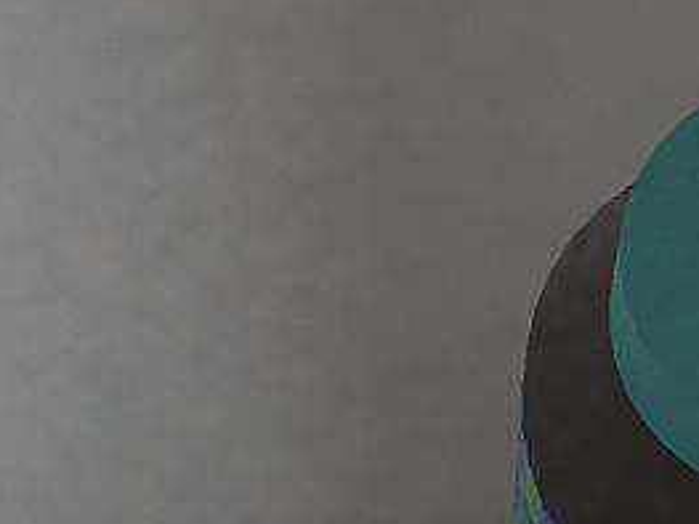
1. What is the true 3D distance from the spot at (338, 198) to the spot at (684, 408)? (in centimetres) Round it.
10
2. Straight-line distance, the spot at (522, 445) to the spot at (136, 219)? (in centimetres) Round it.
8
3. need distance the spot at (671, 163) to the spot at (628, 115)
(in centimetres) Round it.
10
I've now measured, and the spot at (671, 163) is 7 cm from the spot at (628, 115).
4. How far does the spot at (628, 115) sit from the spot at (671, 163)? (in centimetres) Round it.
7
